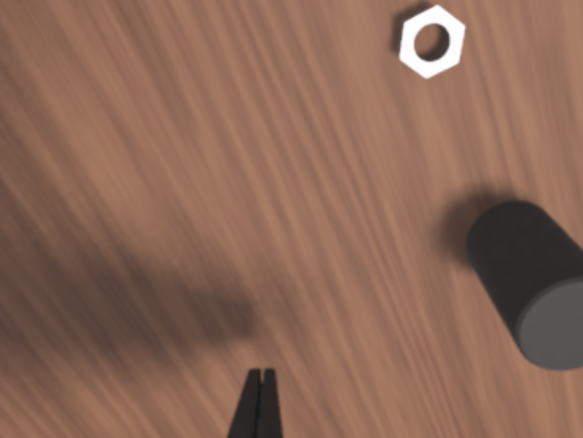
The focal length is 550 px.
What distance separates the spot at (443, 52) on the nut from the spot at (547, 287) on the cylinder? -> 2.2 in
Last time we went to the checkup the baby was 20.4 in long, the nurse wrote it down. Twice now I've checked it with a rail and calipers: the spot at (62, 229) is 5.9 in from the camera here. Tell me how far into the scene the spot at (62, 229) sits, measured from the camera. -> 5.9 in
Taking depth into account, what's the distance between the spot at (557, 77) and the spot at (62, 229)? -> 5.2 in
